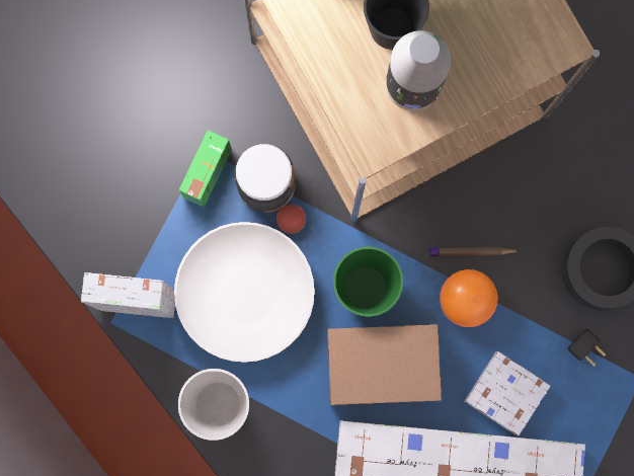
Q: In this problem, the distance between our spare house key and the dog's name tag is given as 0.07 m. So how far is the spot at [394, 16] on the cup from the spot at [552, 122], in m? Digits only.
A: 0.45
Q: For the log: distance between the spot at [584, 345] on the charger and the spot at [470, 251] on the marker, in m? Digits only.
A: 0.2
